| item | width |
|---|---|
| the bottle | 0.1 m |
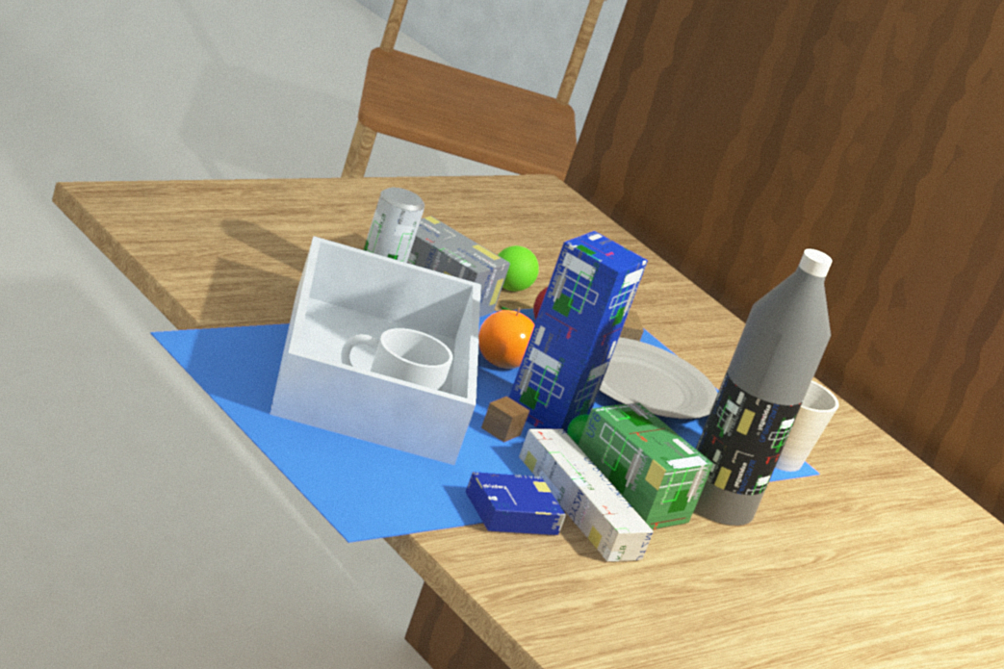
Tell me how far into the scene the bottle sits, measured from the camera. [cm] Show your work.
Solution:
True size ≈ 10.0 cm, as given
Endpoints: (726, 370), (803, 401)
Size in pixels = √((803 − 726)² + (401 − 370)²) = 83 px
Focal length ≈ 2230 px
Depth = focal length × true size ÷ size in pixels = 2230 × 10.0 ÷ 83 = 268.7 cm
